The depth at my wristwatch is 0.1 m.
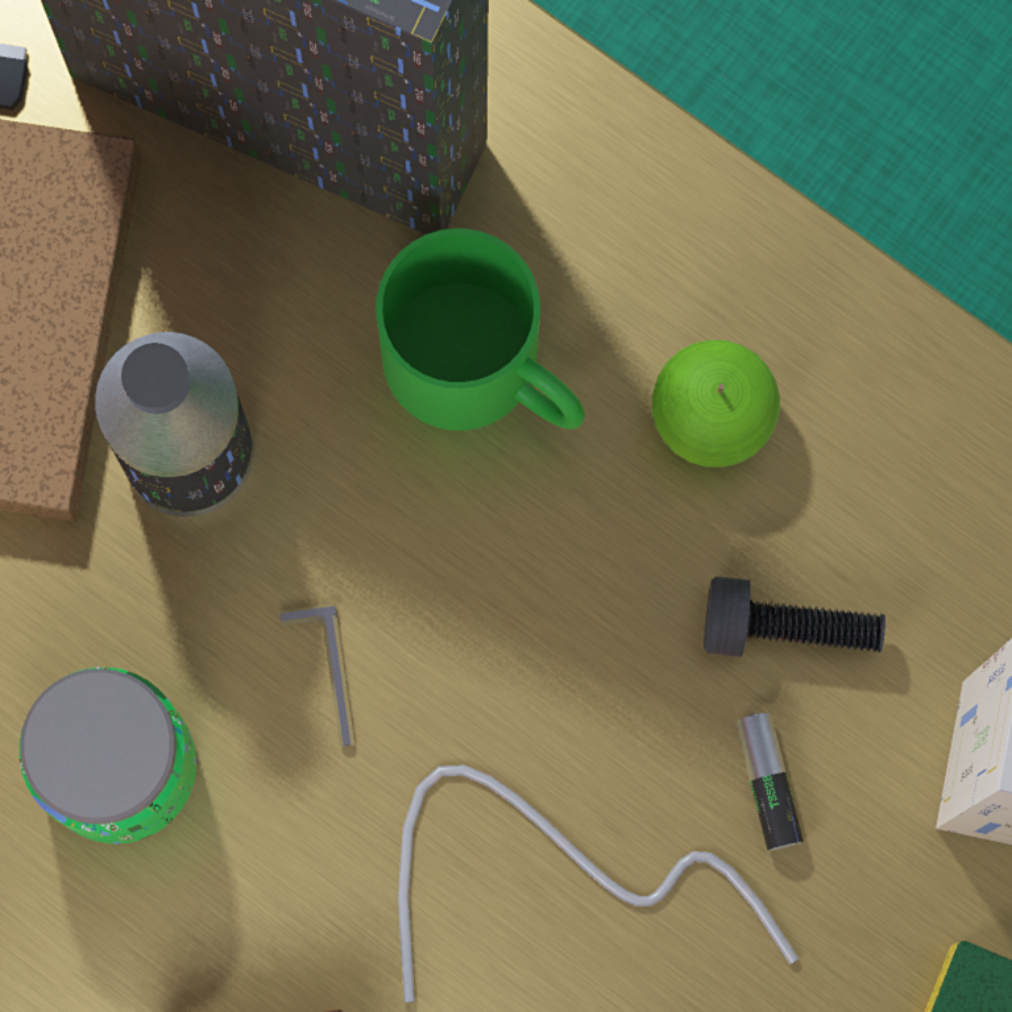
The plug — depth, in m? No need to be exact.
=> 1.7 m
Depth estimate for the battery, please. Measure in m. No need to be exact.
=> 1.6 m
